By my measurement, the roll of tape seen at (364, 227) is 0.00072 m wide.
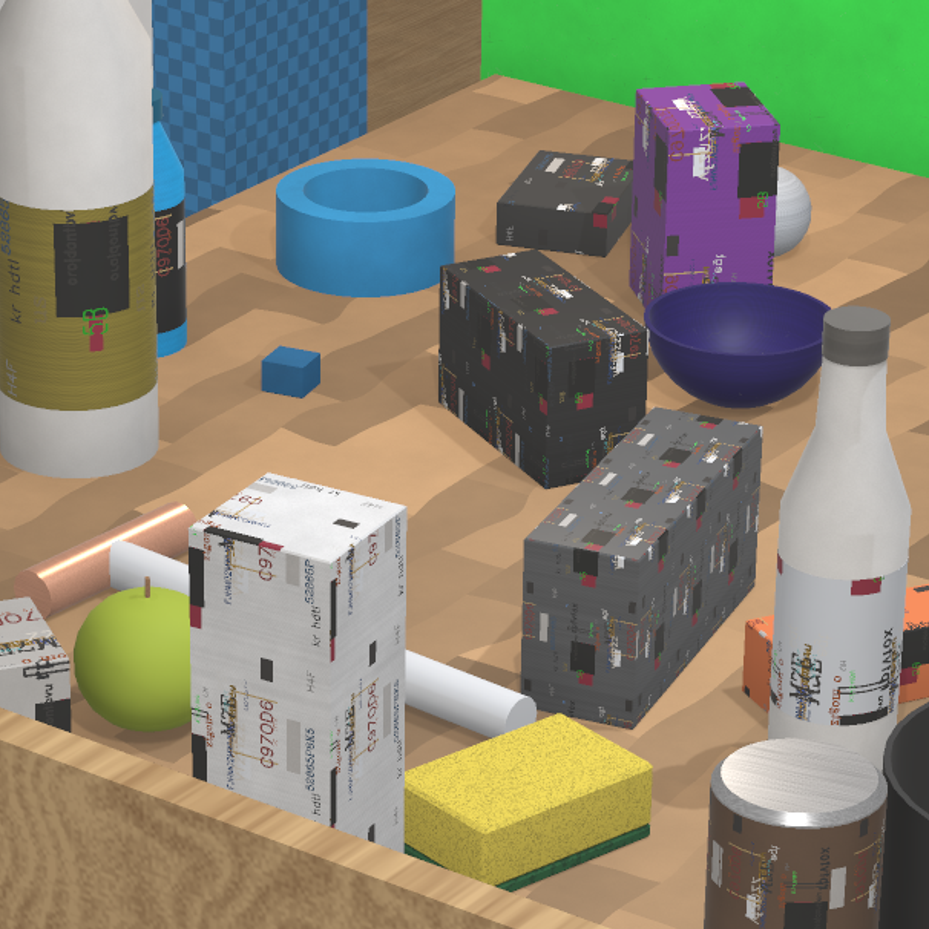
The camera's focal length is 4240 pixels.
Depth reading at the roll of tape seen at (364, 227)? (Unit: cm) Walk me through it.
0.00072 m can't be right, so I'll go by the picture.
True size ≈ 10.7 cm
Edges: (276, 227), (454, 227)
Size in the image = 454 - 276 = 178 px
Depth = focal length · true size / size in the image = 4240 · 10.7 / 178 = 254.9 cm
